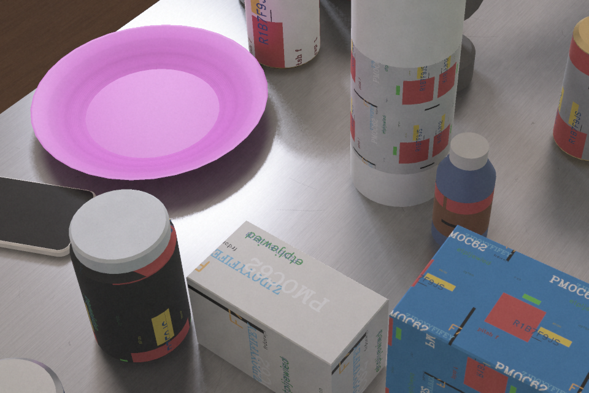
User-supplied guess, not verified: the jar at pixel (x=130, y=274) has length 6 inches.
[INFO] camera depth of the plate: 39 inches
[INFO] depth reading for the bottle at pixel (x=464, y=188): 31 inches
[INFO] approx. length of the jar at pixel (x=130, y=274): 5 inches
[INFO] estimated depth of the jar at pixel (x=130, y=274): 27 inches
